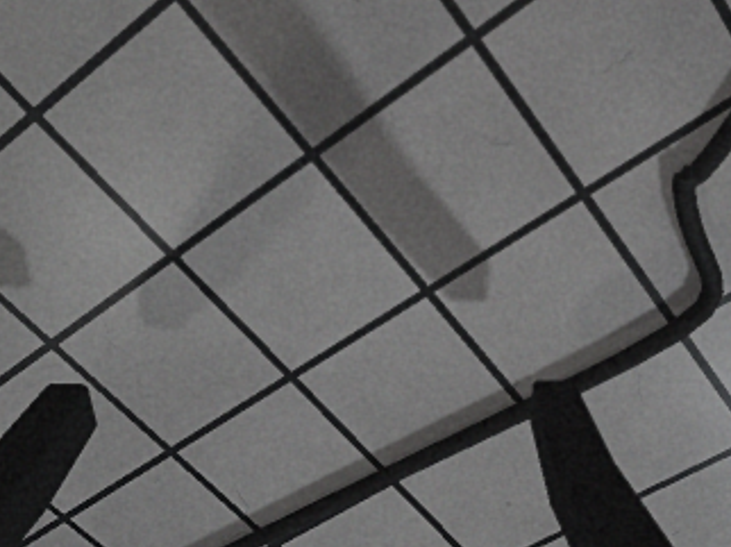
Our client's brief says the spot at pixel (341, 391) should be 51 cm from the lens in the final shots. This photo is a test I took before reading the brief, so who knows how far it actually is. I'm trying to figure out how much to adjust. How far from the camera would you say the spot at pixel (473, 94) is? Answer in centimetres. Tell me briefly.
Estimated at 12 cm.
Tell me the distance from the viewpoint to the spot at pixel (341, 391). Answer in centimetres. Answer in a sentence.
I'd say 15 cm.
